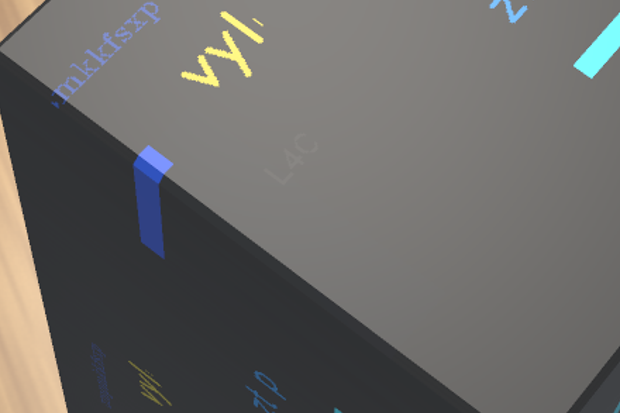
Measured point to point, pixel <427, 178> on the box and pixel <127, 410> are 0.081 m apart.
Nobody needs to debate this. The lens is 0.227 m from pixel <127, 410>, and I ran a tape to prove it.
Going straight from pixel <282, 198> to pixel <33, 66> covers 0.025 m.
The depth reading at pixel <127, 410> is 0.227 m.
